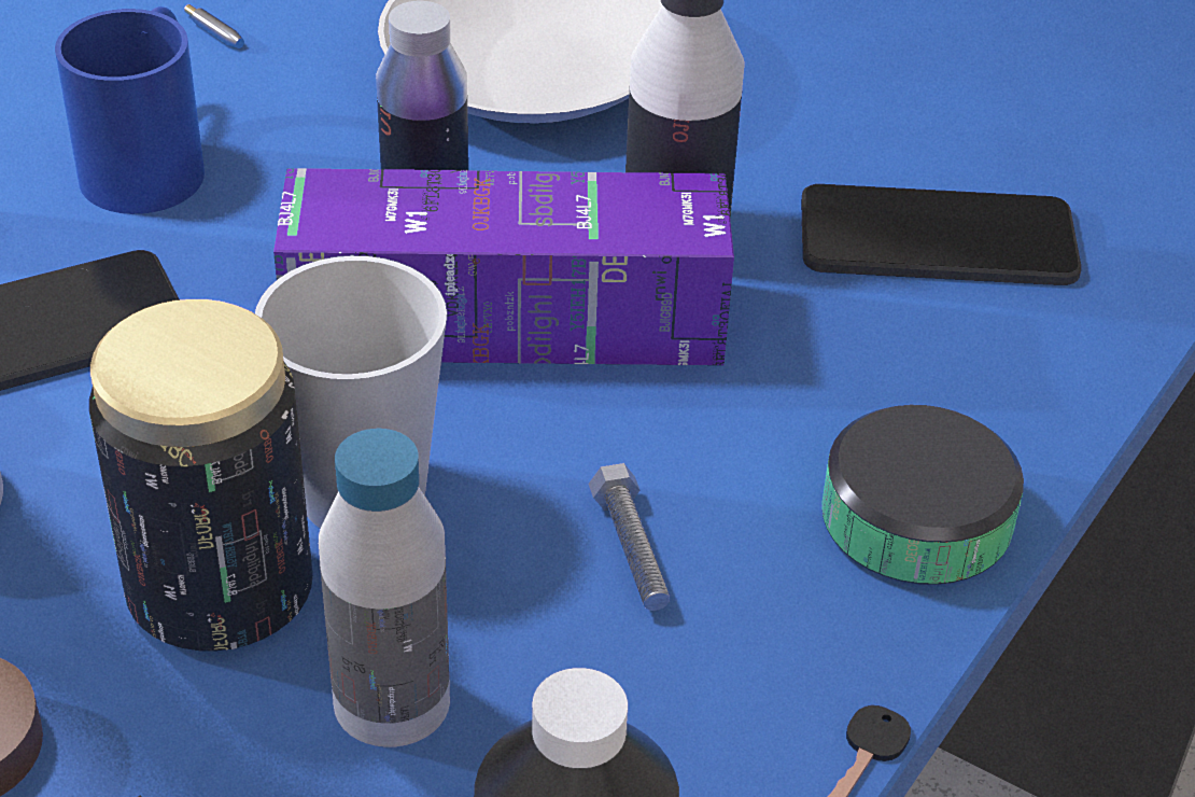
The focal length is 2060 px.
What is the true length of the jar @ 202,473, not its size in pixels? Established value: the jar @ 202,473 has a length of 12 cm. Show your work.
Actual size: about 12.0 cm (given)
No estimate is needed, so the answer is 12.0 cm.
